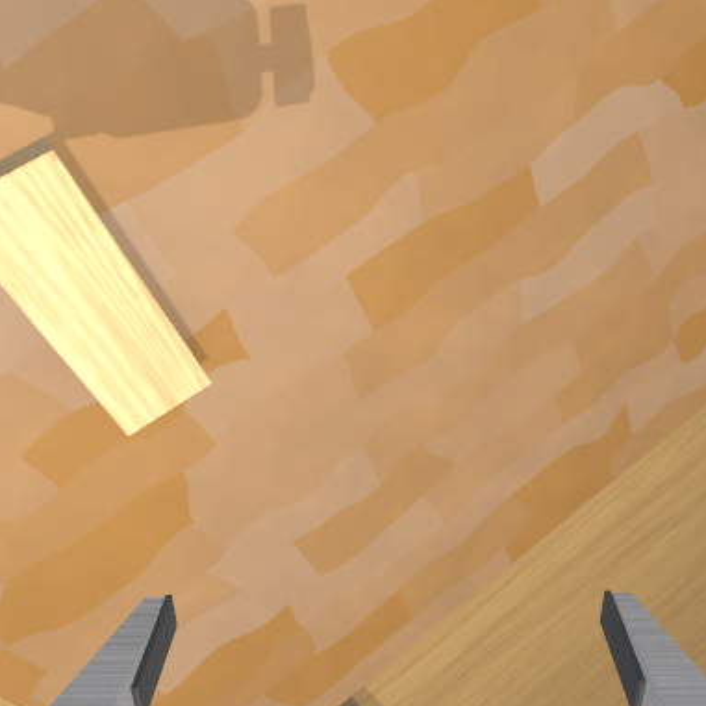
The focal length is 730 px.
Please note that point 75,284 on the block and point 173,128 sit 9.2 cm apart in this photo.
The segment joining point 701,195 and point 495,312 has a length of 20.8 cm.
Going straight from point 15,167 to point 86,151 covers 4.1 cm.
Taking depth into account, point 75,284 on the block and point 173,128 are 9.2 cm apart.
